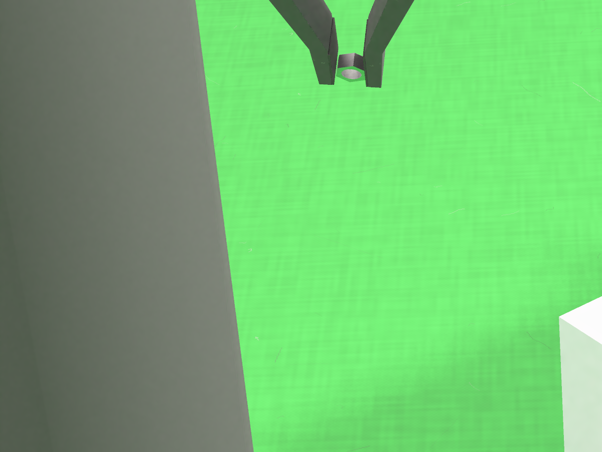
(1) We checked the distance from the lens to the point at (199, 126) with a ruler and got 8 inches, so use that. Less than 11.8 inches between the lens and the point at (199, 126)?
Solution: Yes
